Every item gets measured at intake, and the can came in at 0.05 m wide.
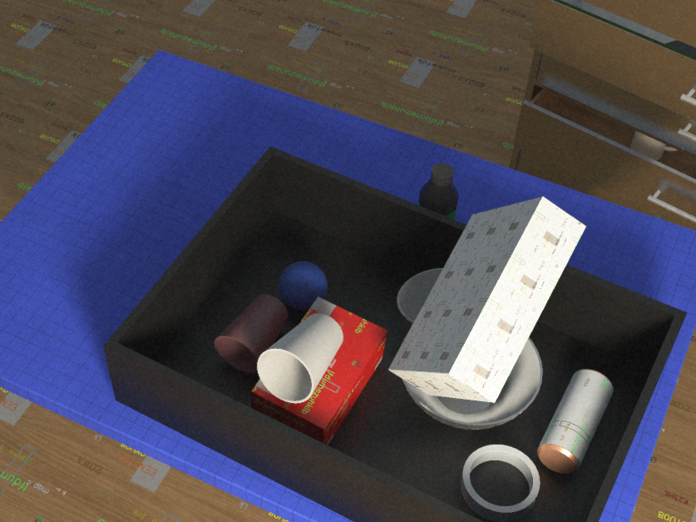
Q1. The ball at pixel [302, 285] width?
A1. 0.06 m

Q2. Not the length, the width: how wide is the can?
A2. 0.05 m

